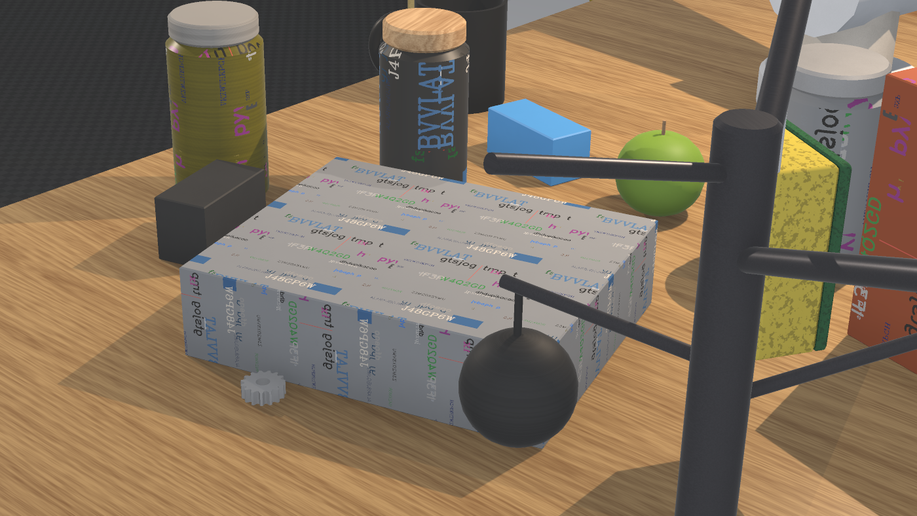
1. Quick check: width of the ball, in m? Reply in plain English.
Width-wise, the ball comes in at 0.049 m.
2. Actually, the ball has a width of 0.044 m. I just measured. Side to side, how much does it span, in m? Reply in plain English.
Width-wise, the ball comes in at 0.044 m.
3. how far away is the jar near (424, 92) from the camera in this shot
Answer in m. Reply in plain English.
Measured from the camera, the jar near (424, 92) is 0.904 m away.
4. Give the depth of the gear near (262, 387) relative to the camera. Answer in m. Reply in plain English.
The gear near (262, 387) is at a depth of 0.732 m.
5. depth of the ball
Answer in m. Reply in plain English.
The distance between the lens and the ball is 0.548 m.
